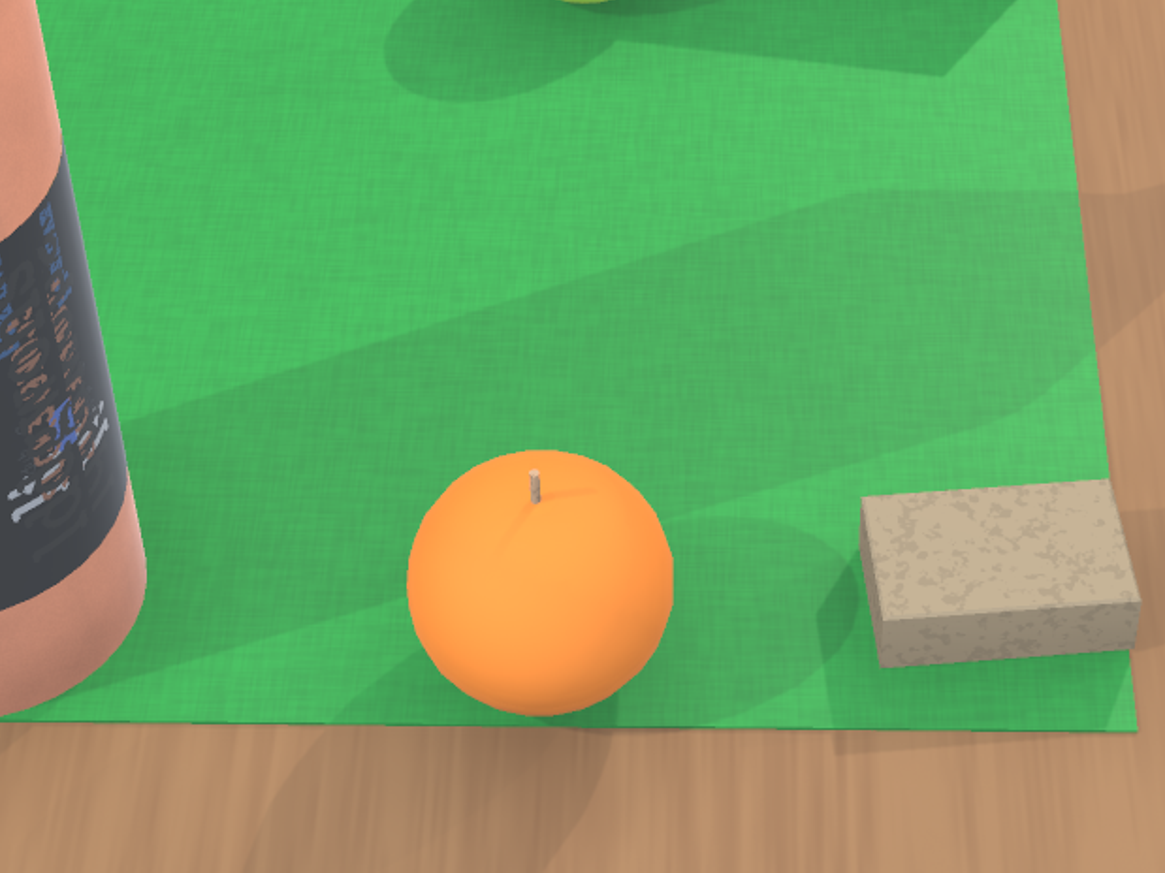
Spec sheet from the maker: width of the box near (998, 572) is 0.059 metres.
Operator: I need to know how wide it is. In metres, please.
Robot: 0.059
